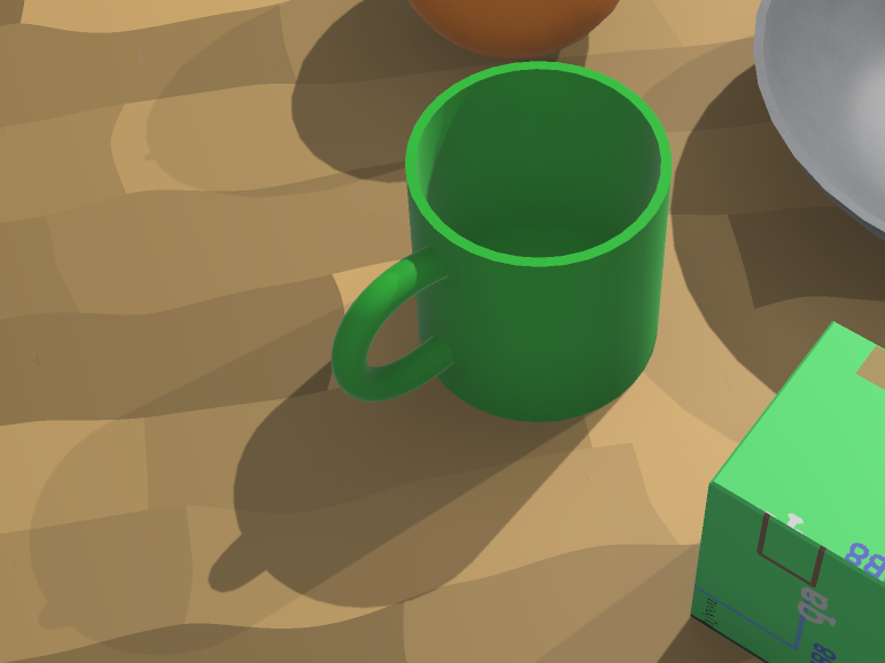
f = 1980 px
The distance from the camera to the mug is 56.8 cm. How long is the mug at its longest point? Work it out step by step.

Depth ≈ 56.8 cm (given)
Opposite edges: (485, 410), (529, 62)
Span in the image = sqrt((529 - 485)^2 + (410 - 62)^2) = 351 px
Actual span = depth * span in the image / focal length = 56.8 * 351 / 1980 = 10.1 cm
